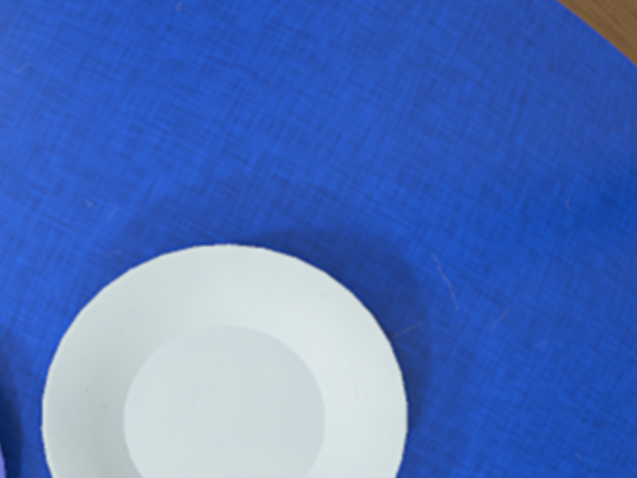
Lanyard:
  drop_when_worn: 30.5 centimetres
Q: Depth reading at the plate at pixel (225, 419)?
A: 31.3 centimetres
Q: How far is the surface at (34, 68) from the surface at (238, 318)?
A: 19.8 centimetres
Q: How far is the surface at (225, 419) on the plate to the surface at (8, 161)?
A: 20.3 centimetres
